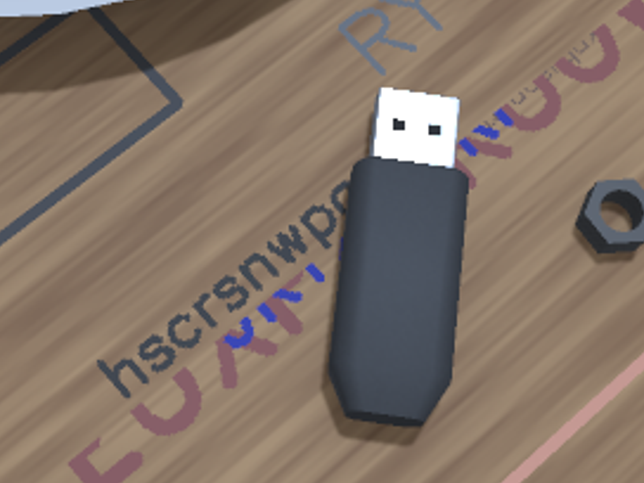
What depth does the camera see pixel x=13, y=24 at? I'd estimate 20.2 cm.
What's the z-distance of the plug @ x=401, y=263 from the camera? Close to 18.6 cm.
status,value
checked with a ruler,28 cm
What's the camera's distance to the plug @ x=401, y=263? It's 28 cm.
